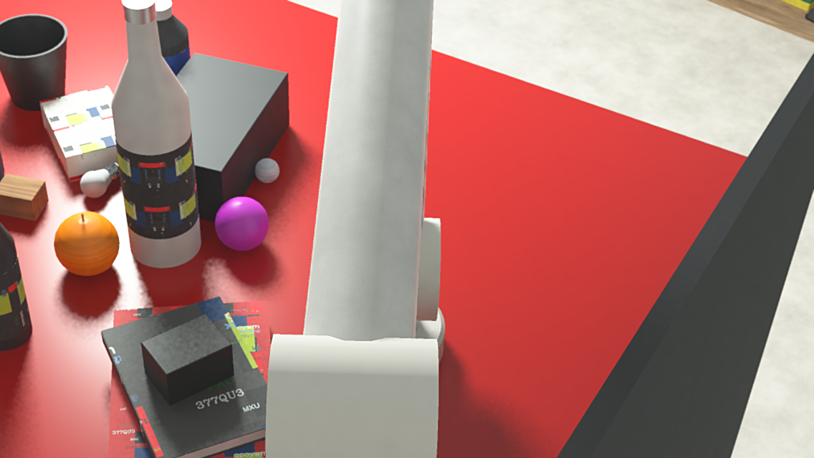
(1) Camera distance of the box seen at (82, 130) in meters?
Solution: It's roughly 1.57 meters from the lens.
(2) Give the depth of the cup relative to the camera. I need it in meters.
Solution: Depth: 1.61 meters.
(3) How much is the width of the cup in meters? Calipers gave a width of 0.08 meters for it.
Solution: 0.08 meters wide.
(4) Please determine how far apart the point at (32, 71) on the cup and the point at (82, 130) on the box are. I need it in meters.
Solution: Straight line: 0.1 meters.
